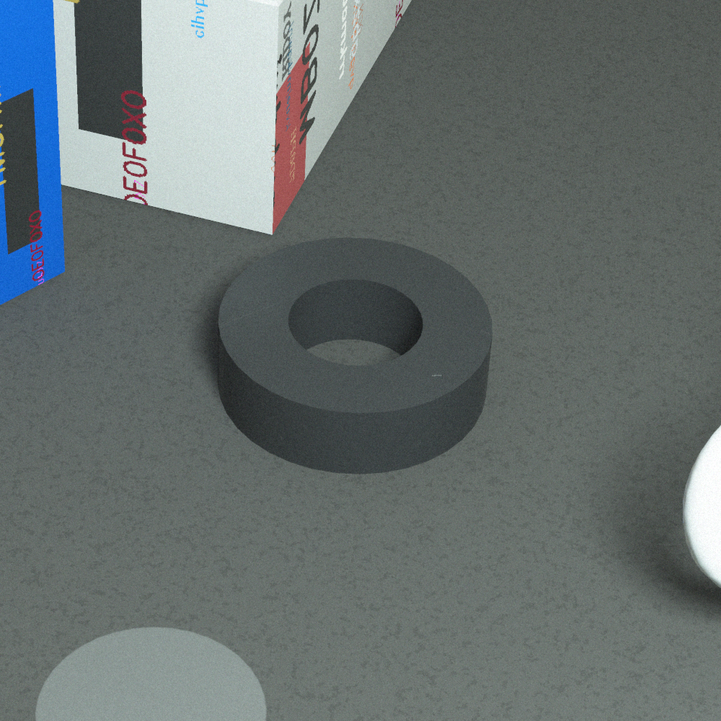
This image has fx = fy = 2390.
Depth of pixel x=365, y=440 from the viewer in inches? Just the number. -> 21.6
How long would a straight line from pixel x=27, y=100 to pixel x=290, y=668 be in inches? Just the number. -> 6
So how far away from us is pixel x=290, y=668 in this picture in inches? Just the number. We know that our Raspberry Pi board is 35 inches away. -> 20
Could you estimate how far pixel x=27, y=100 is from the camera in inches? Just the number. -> 22.2
